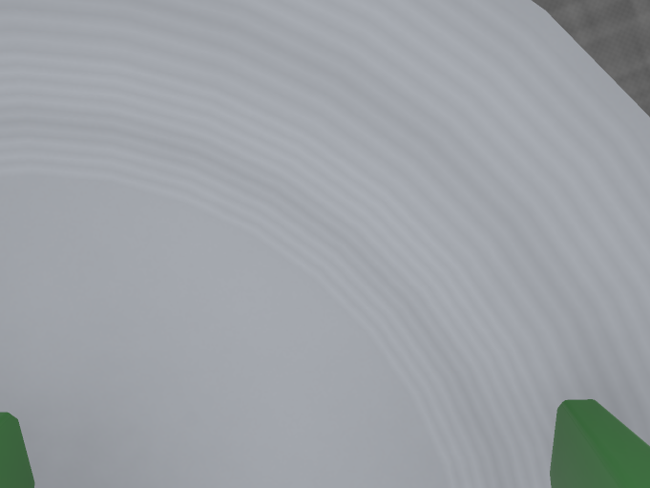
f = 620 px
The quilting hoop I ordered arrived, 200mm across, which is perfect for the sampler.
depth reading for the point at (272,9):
99mm.
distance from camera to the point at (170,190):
108mm.
